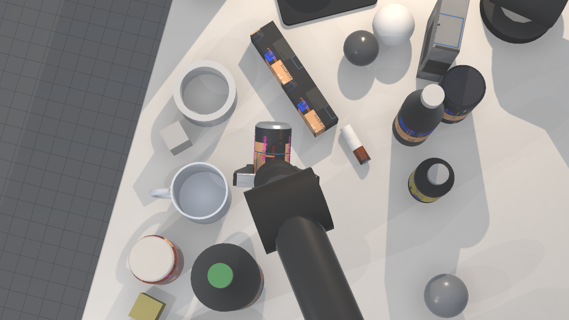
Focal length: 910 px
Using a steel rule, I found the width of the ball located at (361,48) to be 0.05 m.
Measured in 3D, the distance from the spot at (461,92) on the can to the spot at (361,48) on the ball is 0.16 m.
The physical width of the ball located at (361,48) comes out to 0.05 m.
